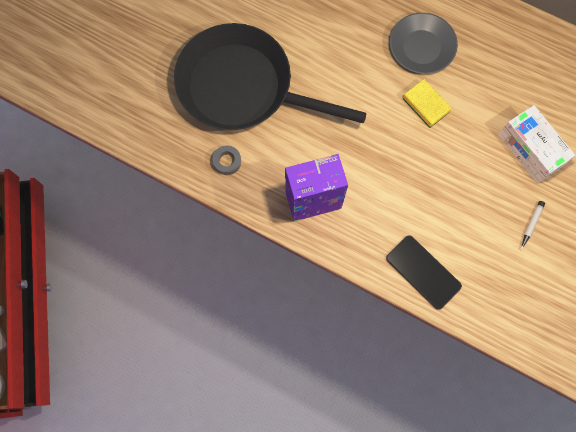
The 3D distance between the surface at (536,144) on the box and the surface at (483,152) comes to 0.11 meters.
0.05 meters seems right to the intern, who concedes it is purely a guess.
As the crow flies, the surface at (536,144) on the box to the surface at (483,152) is 0.11 meters.
